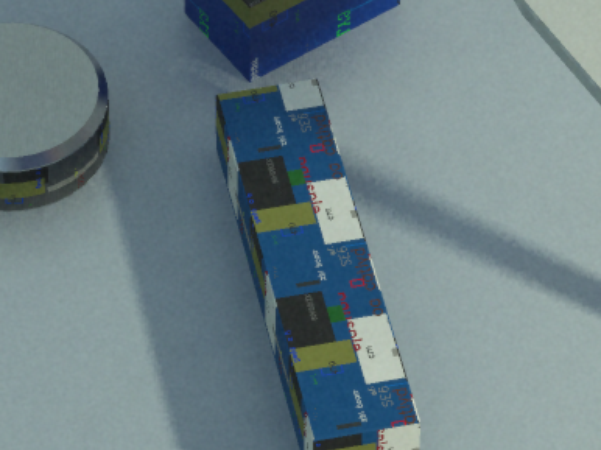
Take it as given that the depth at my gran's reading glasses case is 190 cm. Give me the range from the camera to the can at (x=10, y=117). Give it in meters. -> roughly 1.97 metres
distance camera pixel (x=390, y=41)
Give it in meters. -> roughly 2.05 metres
